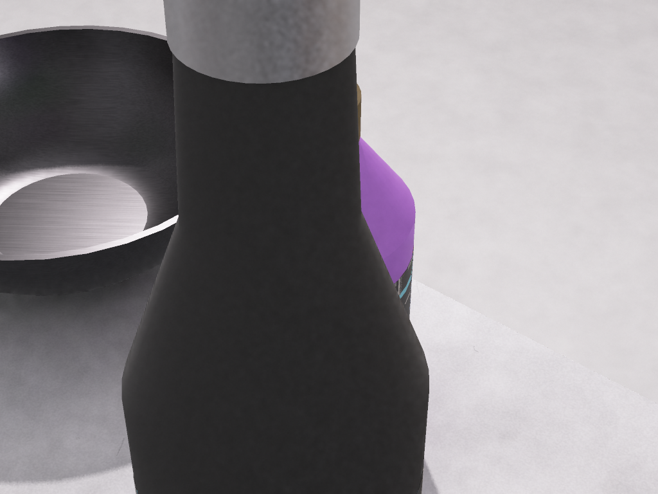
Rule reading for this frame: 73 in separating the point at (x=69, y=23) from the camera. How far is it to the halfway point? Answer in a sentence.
That would be 36.5 in.
